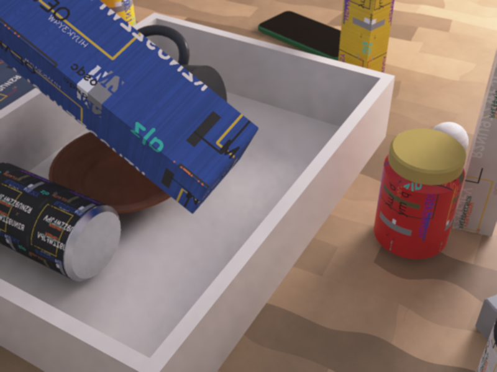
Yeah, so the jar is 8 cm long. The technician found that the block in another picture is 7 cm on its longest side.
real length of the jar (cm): 8
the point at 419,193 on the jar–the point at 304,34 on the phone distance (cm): 30
